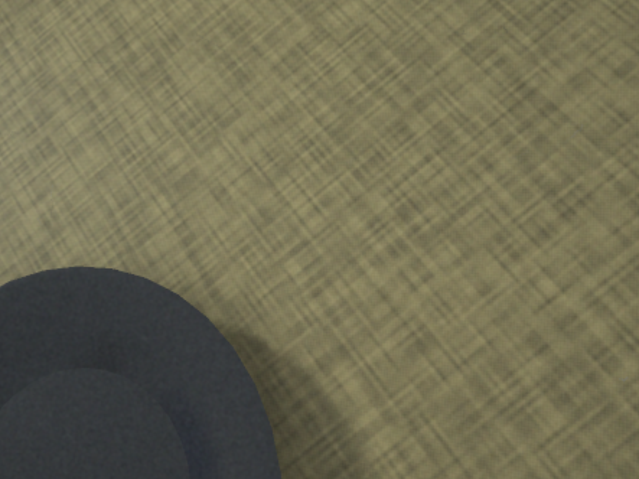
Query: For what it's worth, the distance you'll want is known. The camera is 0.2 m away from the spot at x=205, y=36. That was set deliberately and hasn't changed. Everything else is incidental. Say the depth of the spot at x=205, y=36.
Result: 0.2 m
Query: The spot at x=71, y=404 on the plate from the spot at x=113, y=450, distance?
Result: about 0.019 m
